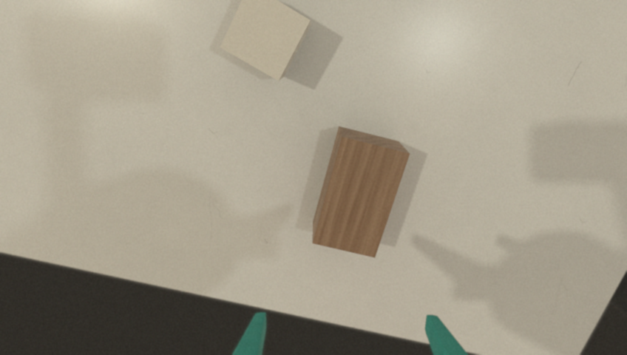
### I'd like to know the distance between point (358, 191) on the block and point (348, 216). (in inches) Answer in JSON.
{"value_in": 0.6}

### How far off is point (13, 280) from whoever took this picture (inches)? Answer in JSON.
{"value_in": 51.7}

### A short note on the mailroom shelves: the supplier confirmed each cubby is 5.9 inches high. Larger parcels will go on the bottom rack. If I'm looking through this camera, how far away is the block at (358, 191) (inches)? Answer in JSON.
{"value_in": 7.9}

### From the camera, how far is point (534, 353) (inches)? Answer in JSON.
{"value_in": 10.4}

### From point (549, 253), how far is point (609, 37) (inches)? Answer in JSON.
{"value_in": 4.9}

